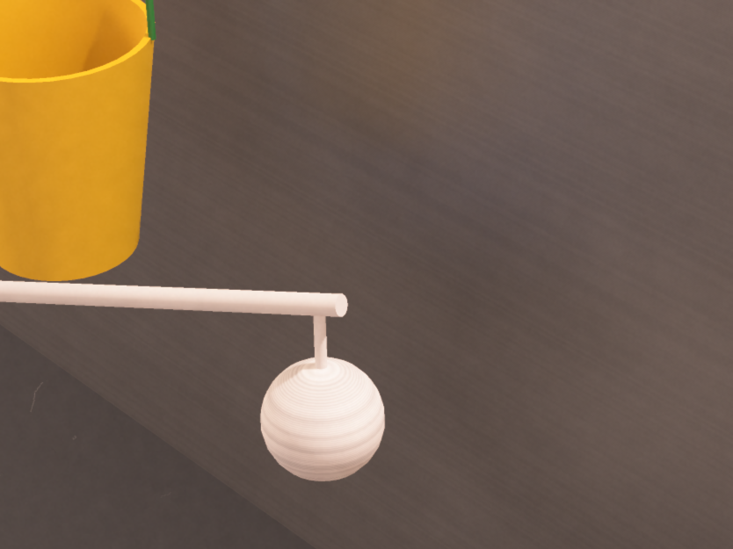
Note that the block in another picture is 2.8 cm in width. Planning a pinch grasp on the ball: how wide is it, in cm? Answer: It's about 3.9 cm across.
